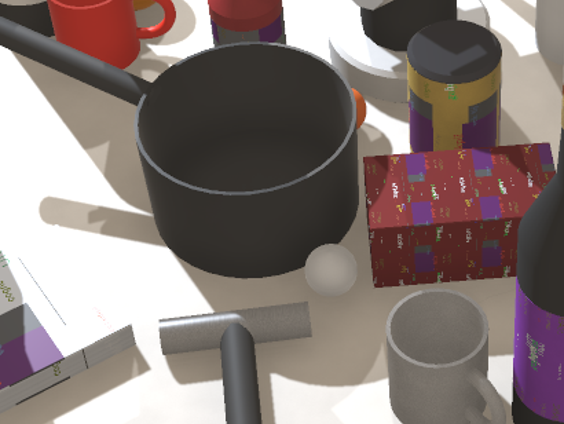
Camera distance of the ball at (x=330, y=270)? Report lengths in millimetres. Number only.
1234
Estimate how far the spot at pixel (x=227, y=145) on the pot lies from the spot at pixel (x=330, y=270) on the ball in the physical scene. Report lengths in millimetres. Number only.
193
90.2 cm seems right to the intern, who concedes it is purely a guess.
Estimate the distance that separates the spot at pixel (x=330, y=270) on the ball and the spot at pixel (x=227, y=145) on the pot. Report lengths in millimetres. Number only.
193
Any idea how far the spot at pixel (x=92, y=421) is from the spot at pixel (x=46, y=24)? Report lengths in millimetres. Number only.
433
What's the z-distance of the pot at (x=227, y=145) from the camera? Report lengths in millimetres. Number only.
1379
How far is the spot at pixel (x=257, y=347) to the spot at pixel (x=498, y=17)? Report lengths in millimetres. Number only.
419
